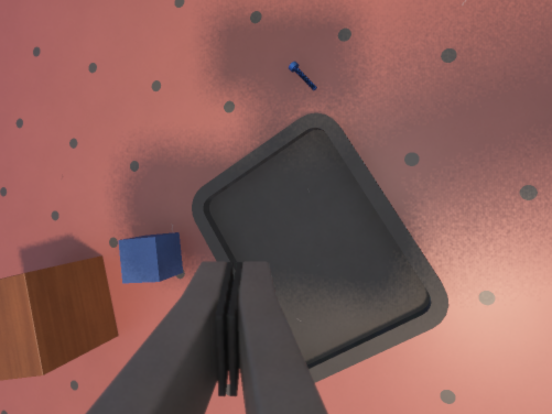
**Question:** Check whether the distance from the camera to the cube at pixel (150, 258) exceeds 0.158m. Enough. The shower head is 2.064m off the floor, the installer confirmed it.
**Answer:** Yes.

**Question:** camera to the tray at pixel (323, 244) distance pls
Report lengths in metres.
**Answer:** About 0.212m.

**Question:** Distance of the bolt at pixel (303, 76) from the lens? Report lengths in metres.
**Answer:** About 0.21m.

